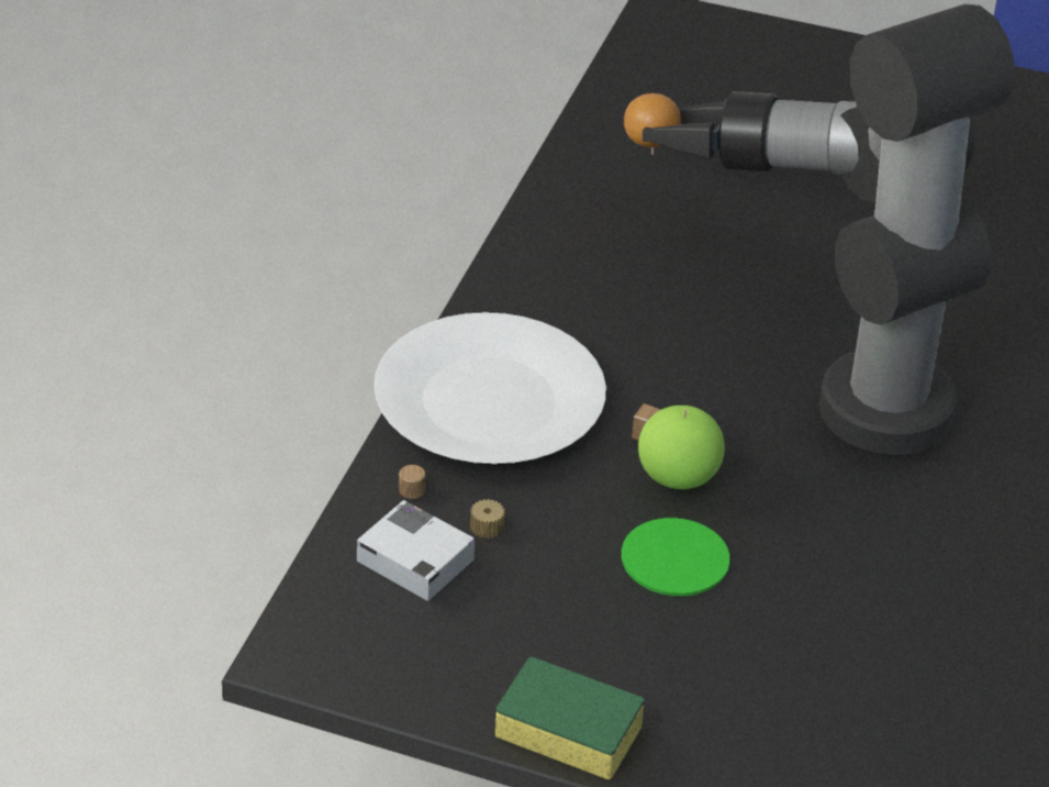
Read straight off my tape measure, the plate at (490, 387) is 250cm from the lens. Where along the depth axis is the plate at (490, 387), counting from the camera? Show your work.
Distance from the camera ≈ 250.0 cm (from the question)
So the depth is 250.0 cm.
